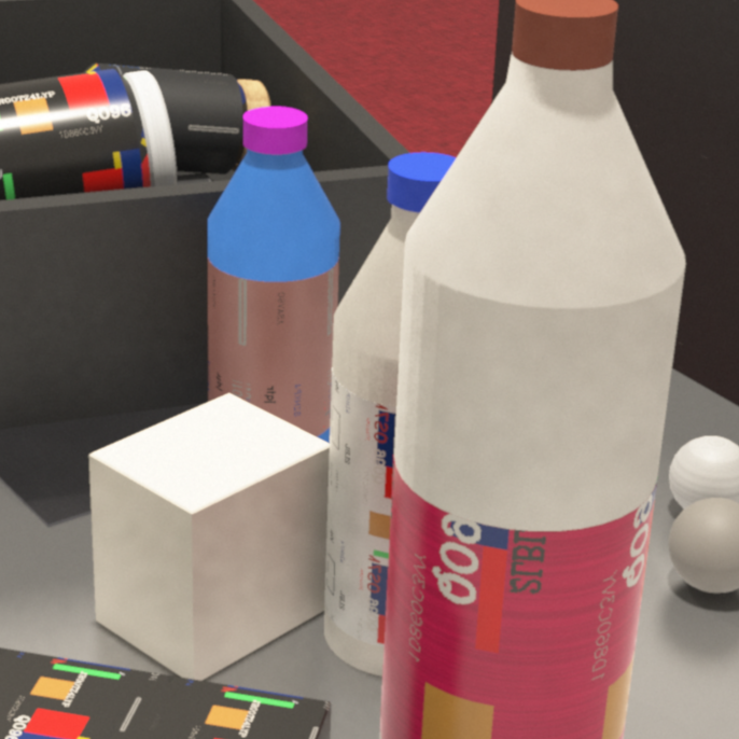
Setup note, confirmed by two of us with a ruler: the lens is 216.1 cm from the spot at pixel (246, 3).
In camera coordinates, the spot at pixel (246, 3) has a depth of 216.1 cm.
